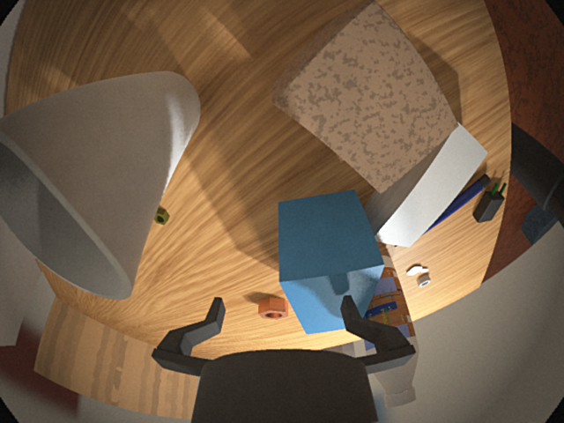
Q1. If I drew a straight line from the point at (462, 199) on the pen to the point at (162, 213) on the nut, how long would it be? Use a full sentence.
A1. In the real scene, the point at (462, 199) on the pen and the point at (162, 213) on the nut are separated by 26.3 centimetres, point to point.

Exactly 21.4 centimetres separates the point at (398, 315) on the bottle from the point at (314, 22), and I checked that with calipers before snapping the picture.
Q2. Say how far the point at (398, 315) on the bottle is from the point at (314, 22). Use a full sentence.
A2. Measured point to point, the point at (398, 315) on the bottle and the point at (314, 22) are 21.4 centimetres apart.

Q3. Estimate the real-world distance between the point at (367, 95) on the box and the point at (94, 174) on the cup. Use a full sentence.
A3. Going straight from the point at (367, 95) on the box to the point at (94, 174) on the cup covers 7.5 centimetres.

